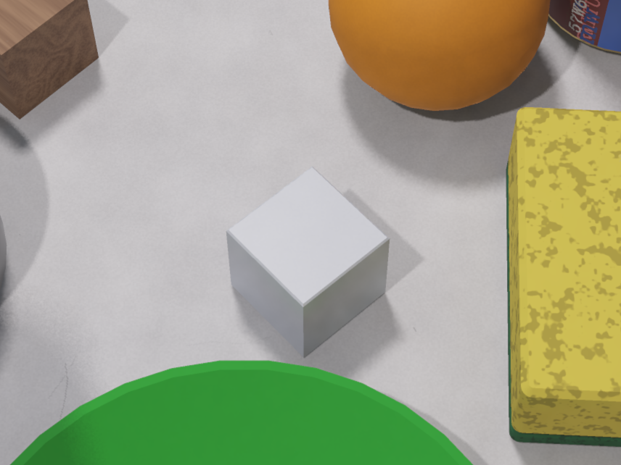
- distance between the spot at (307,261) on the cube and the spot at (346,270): 12 millimetres
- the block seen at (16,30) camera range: 495 millimetres
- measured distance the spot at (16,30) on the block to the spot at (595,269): 195 millimetres
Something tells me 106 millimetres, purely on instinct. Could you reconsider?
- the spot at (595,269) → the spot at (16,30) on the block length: 195 millimetres
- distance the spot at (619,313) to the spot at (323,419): 90 millimetres
